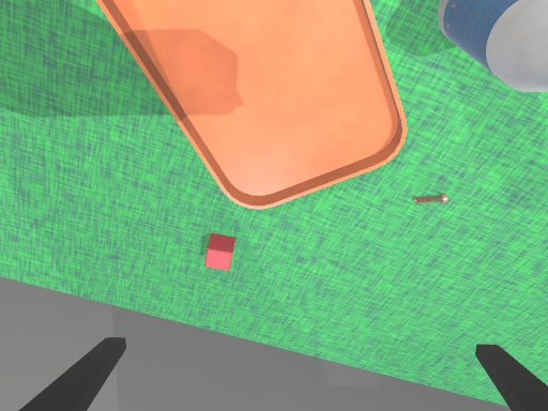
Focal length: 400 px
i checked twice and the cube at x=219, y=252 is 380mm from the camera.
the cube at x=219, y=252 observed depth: 380mm.
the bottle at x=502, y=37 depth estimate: 192mm.
